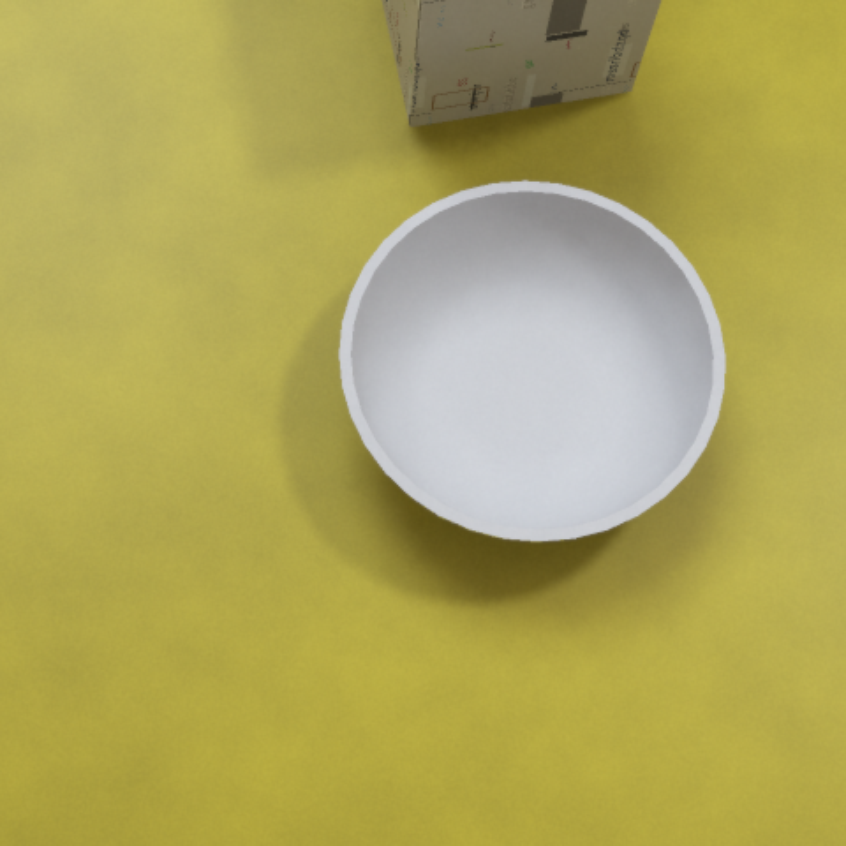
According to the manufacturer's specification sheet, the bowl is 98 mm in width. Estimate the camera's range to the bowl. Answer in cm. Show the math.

Real size ≈ 9.8 cm (from the question)
Opposite edges: (341, 361), (723, 361)
Apparent size = 723 - 341 = 382 px
Focal length ≈ 1740 px
Distance = focal length × real size / apparent size = 1740 × 9.8 / 382 = 44.6 cm
